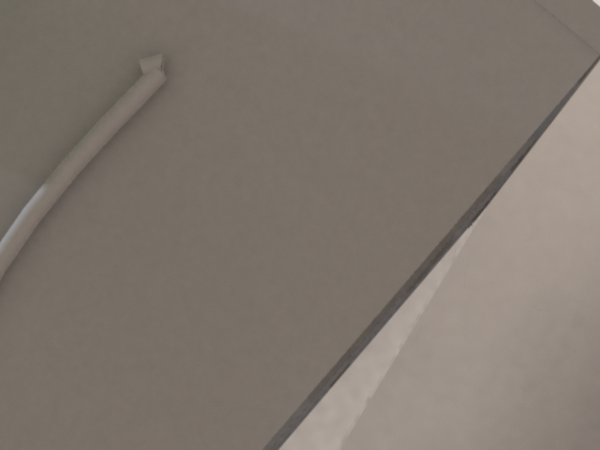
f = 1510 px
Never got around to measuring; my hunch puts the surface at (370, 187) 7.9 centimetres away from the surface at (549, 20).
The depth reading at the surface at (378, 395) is 159.4 centimetres.
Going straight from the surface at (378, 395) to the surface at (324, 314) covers 109.9 centimetres.
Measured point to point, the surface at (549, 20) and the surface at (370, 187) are 8.5 centimetres apart.
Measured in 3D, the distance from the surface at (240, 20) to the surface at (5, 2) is 8.1 centimetres.
